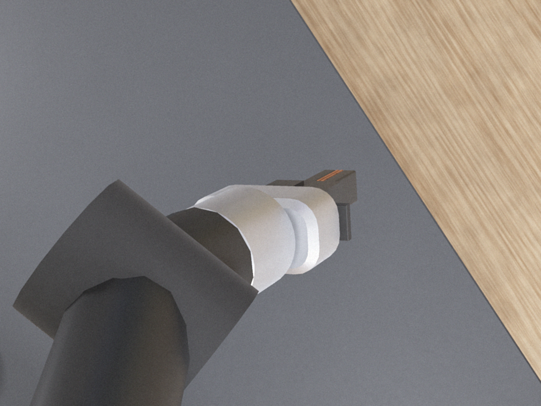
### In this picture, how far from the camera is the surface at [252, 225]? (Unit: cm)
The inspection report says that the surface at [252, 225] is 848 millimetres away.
Based on your figure, 84.8 cm.

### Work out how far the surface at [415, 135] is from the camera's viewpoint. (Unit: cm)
That's 260 cm.

